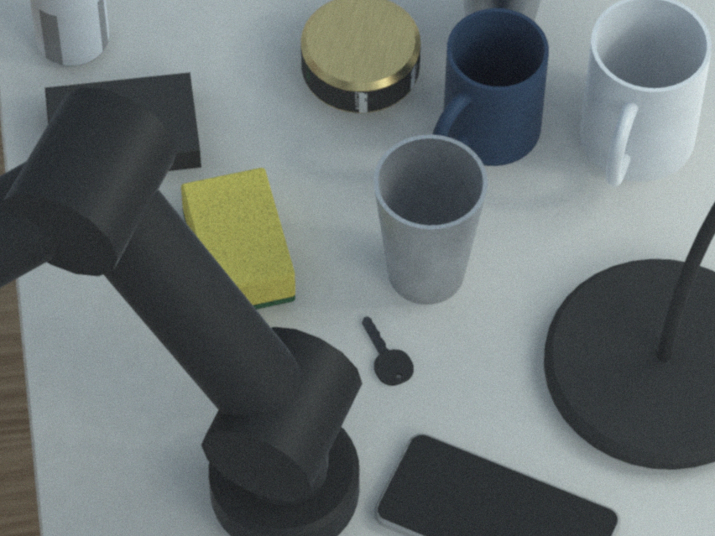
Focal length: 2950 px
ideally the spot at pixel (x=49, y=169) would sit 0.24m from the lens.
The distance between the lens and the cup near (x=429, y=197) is 1.99m.
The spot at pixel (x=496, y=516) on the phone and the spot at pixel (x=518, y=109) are 0.29m apart.
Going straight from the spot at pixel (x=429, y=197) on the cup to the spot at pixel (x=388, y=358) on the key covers 0.11m.
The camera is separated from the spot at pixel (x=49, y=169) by 1.67m.
